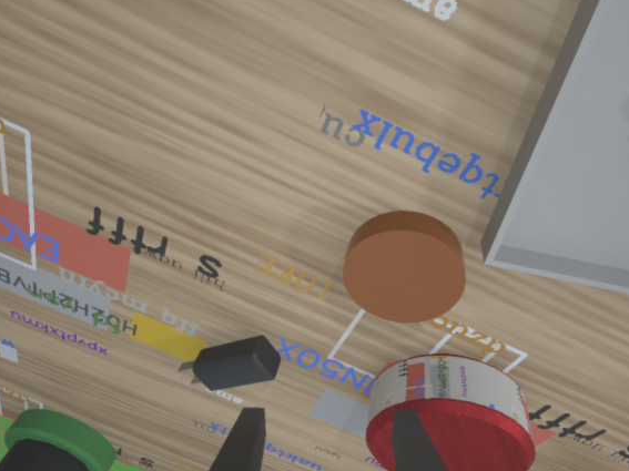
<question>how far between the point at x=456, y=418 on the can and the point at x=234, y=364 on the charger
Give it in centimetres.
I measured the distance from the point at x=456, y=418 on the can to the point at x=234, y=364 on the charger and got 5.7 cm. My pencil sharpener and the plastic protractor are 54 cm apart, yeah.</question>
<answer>5.7 cm</answer>
